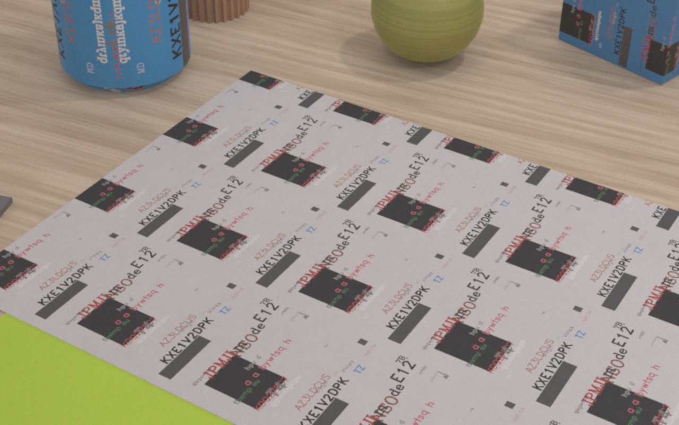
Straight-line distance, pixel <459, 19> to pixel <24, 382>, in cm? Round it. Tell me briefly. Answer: The distance is about 29cm.
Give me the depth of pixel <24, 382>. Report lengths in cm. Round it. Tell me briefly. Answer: Roughly 45cm from the viewpoint.
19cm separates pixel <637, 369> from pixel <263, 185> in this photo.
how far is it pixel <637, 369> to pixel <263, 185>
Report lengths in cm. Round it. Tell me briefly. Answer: According to the information above, 19cm.
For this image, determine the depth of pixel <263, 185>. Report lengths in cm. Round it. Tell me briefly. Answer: That's 55cm.
